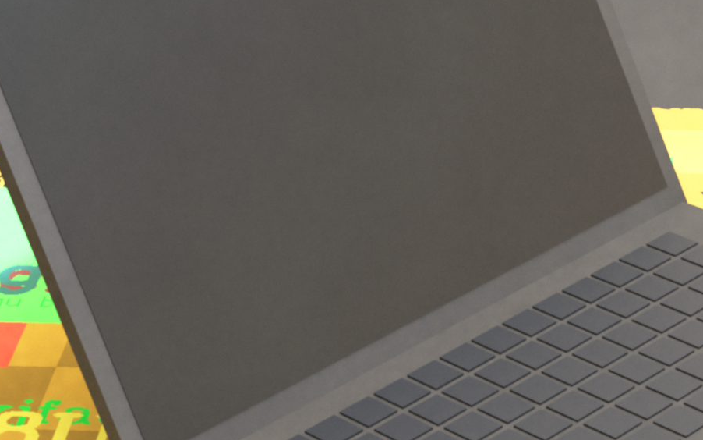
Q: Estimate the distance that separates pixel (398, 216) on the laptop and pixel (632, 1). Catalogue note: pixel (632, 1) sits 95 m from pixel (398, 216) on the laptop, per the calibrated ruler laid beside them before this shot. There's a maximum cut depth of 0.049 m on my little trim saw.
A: I think there's been a mix-up: it looks like 1.45 m, not 95 m.
